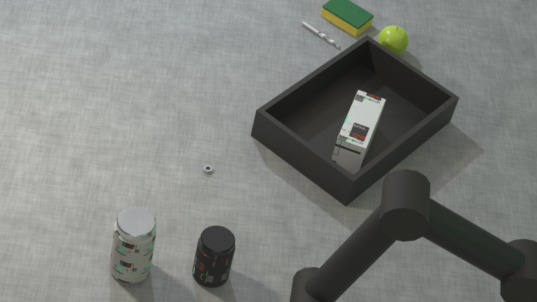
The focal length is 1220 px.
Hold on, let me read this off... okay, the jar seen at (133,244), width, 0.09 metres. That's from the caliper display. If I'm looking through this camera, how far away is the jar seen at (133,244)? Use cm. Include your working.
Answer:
Real span ≈ 9.0 cm (your figure)
Edges: (112, 242), (153, 247)
Apparent span = √((153 − 112)² + (247 − 242)²) = 41 px
Depth = focal length × real span / apparent span = 1220 × 9.0 / 41 = 267.8 cm
